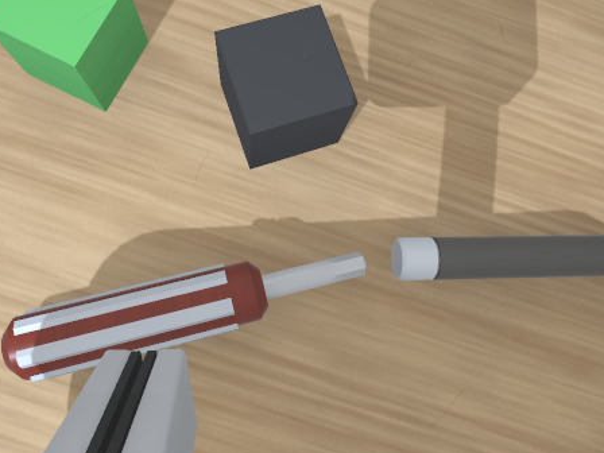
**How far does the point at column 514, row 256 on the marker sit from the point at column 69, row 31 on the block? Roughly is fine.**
6 inches

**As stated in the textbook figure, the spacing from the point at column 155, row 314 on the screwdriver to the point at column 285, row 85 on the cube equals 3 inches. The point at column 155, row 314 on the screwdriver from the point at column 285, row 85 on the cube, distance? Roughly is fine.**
3 inches

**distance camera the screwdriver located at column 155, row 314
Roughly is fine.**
5 inches

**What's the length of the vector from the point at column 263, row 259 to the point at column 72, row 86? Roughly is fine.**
3 inches

